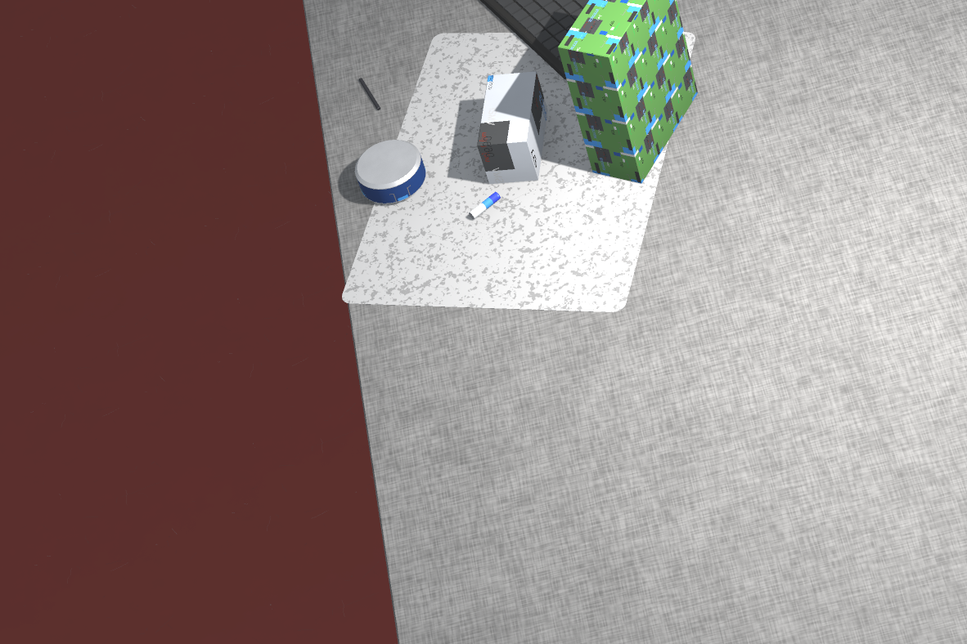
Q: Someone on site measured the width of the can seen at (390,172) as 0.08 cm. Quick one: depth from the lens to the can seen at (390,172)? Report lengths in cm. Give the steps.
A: 0.08 cm can't be right, so I'll go by the picture.
Actual span ≈ 8.3 cm
Edge pixels: (358, 182), (422, 161)
Span in pixels = √((422 - 358)² + (182 - 161)²) = 67 px
Focal length ≈ 2520 px
Depth = focal length × actual span / span in pixels = 2520 × 8.3 / 67 = 312.2 cm
